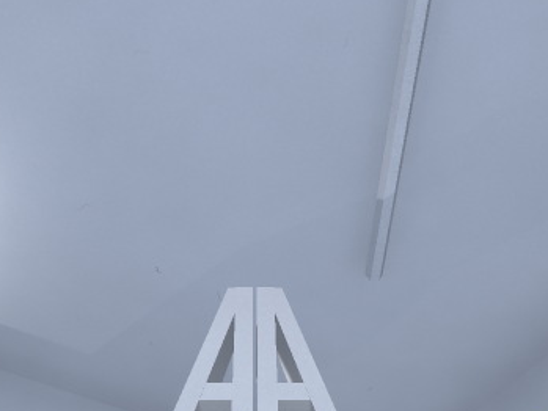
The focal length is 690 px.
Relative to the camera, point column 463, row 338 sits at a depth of 213 mm.
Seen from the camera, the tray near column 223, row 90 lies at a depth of 156 mm.
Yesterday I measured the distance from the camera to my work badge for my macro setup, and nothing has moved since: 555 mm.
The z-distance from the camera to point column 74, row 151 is 166 mm.
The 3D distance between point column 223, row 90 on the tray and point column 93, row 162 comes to 39 mm.
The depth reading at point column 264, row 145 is 166 mm.
